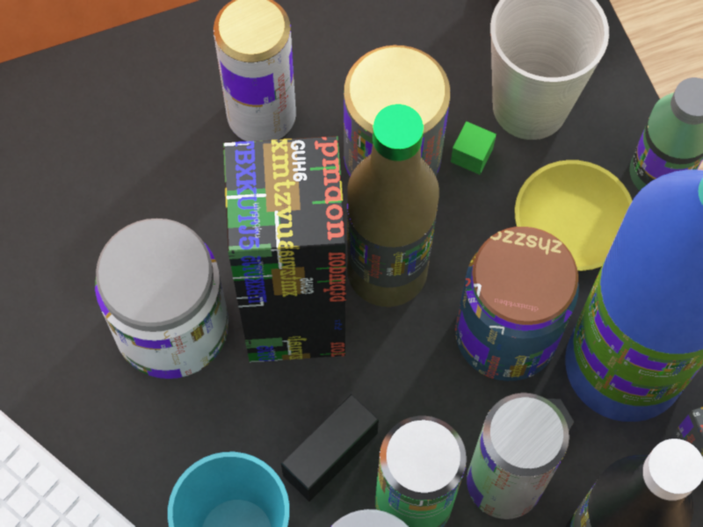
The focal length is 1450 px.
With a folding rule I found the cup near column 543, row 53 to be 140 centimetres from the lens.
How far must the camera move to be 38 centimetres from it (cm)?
That would be 102 centimetres.
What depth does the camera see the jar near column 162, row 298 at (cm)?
The range from the camera to the jar near column 162, row 298 is 119.8 centimetres.
